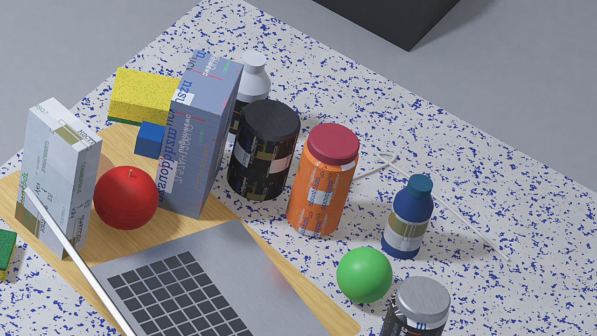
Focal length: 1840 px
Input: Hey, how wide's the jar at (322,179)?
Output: 0.07 m
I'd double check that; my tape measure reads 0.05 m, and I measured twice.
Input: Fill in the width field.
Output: 0.05 m
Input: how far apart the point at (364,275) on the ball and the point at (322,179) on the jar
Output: 0.1 m
